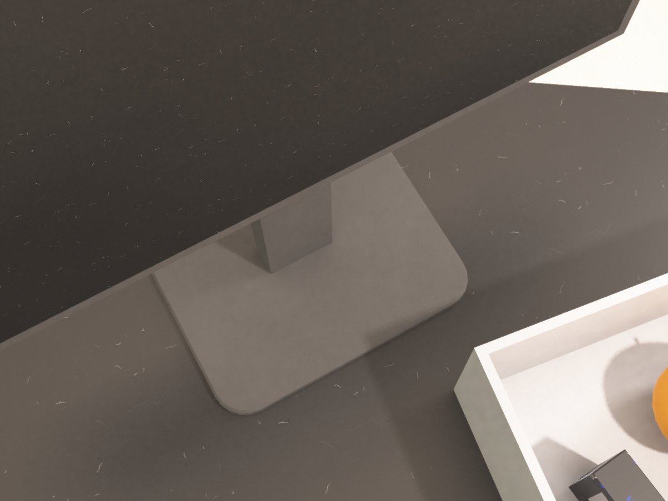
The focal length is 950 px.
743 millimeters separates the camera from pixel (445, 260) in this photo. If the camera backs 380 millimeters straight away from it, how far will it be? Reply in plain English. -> It works out to 1123 millimeters.
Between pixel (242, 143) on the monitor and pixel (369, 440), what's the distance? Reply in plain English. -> The distance from pixel (242, 143) on the monitor to pixel (369, 440) is 286 millimeters.
